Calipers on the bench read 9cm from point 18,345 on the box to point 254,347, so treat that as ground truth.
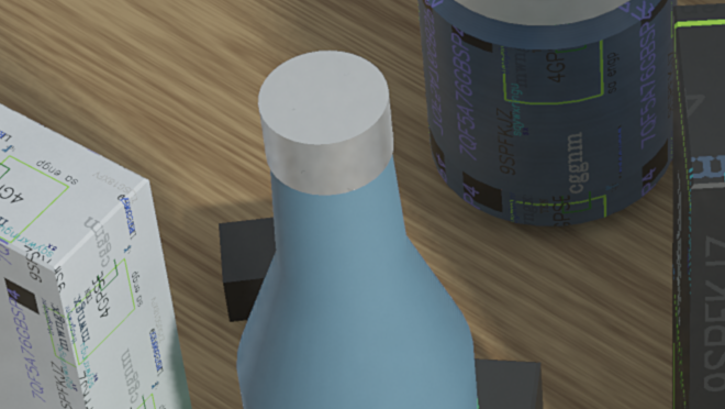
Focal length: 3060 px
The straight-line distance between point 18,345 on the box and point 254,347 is 9cm.
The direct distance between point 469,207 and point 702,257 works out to 30cm.
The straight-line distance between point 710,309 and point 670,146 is 27cm.
